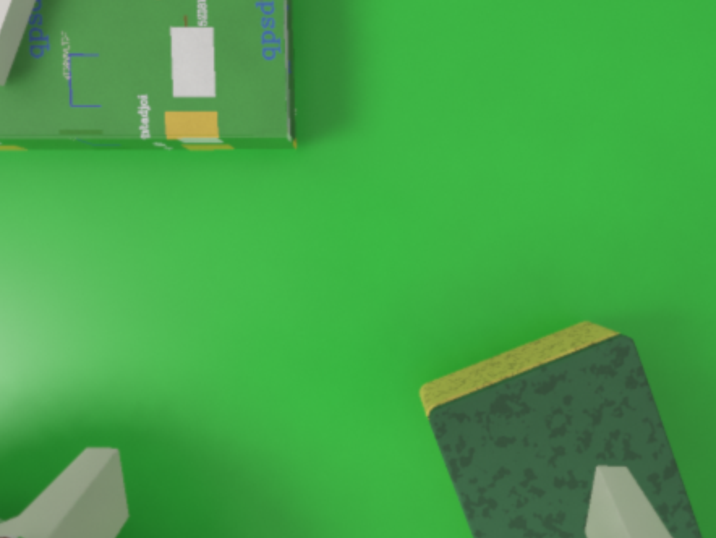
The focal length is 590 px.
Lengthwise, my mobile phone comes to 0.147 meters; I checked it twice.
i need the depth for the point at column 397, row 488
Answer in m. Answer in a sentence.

It's about 0.224 meters away.

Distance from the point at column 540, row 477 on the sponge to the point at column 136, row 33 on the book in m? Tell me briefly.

Roughly 0.19 meters in a straight line.

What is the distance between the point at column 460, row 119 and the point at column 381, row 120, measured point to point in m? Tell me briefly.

~0.03 meters

